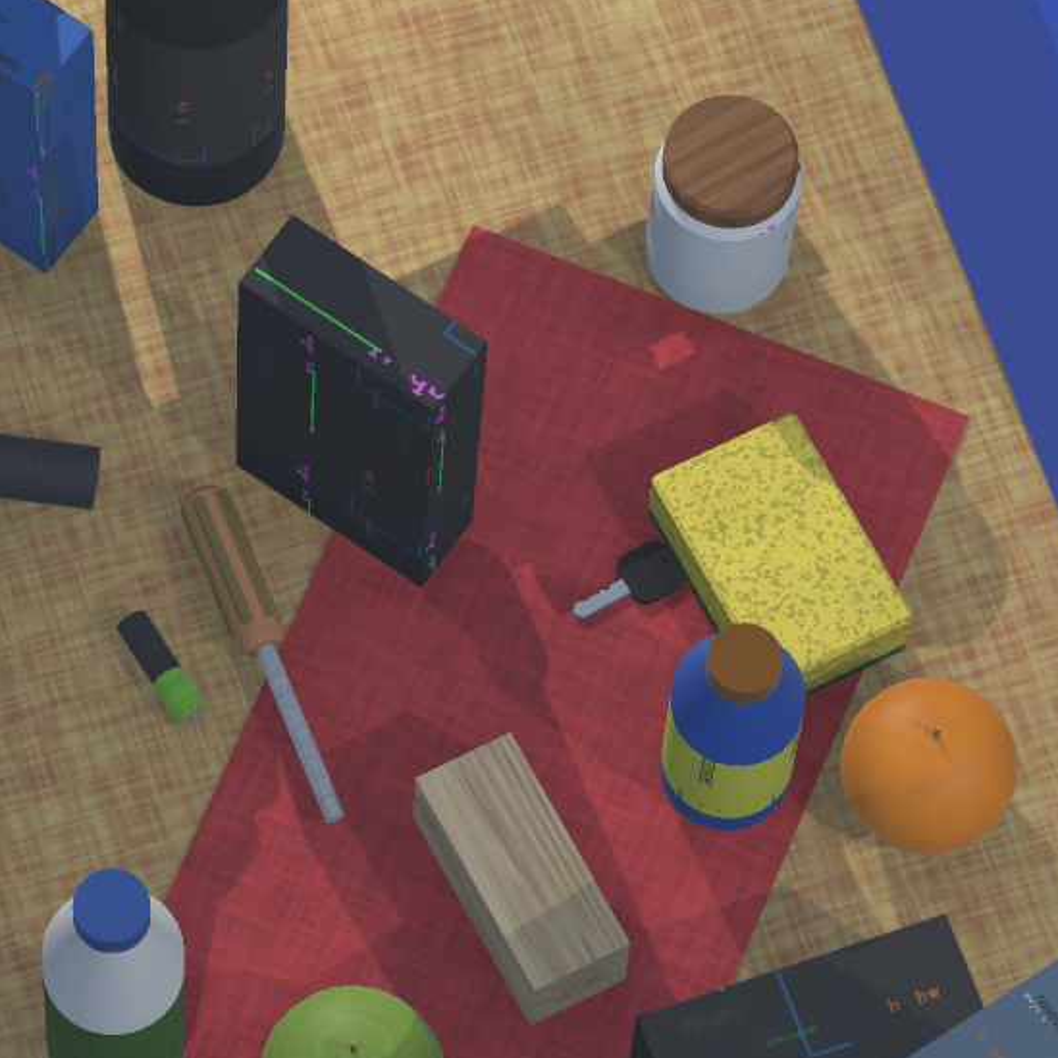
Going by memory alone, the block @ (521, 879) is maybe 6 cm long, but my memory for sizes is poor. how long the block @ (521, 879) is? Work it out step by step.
Distance from the camera ≈ 300.9 cm
Opposite edges: (455, 760), (587, 998)
Size in the image = √((587 − 455)² + (998 − 760)²) = 272 px
Focal length ≈ 7420 px
True size = distance from the camera × size in the image / focal length = 300.9 × 272 / 7420 = 11.0 cm
